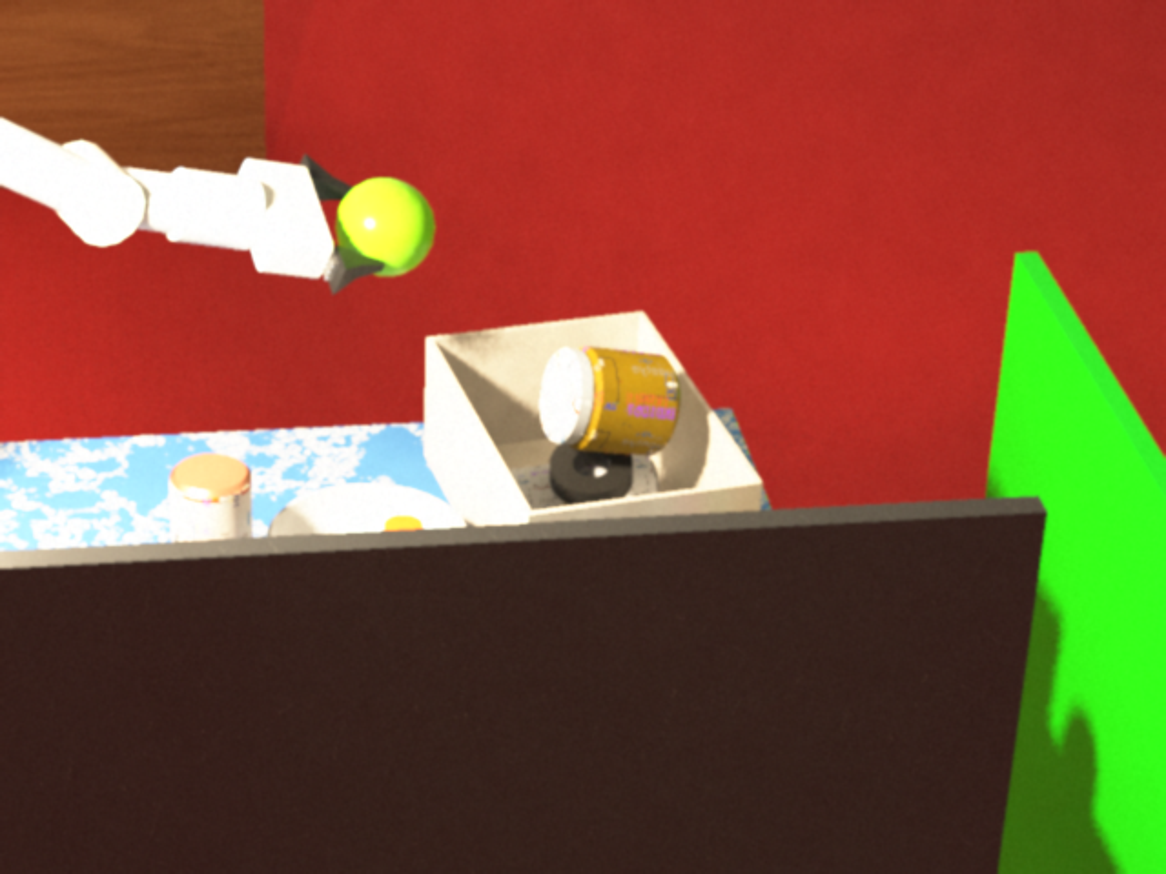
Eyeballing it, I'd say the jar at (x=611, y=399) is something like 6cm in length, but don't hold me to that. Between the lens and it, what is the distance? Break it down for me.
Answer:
Actual span: about 11.8 cm
Endpoints: (541, 394), (679, 406)
Apparent span = sqrt((679 - 541)^2 + (406 - 394)^2) = 139 px
Focal length: about 3100 px
Depth = focal length * actual span / apparent span = 3100 * 11.8 / 139 = 263.2 cm
